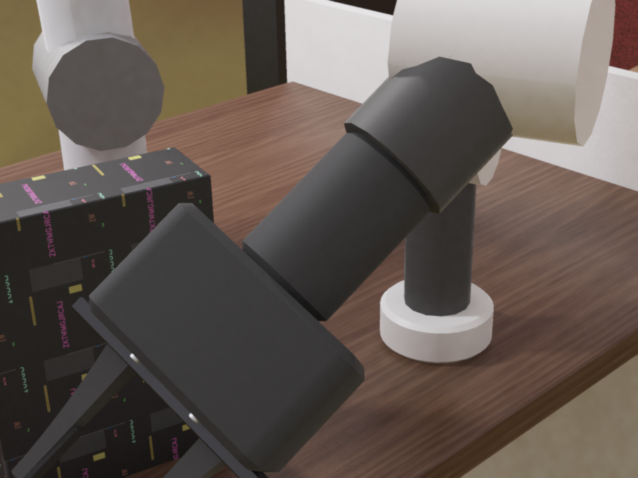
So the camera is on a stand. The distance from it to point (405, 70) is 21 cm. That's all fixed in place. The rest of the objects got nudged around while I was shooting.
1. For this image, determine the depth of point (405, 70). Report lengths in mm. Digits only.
210
